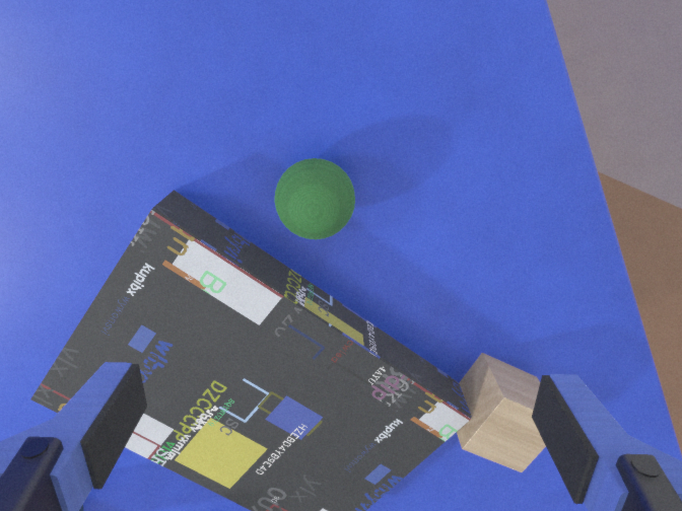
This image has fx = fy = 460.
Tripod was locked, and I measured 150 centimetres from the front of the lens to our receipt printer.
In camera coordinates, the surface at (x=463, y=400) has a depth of 30 centimetres.
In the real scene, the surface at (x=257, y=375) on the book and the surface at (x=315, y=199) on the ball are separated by 12 centimetres, point to point.
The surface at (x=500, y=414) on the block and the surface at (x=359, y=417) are 8 centimetres apart.
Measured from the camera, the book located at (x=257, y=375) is 28 centimetres away.
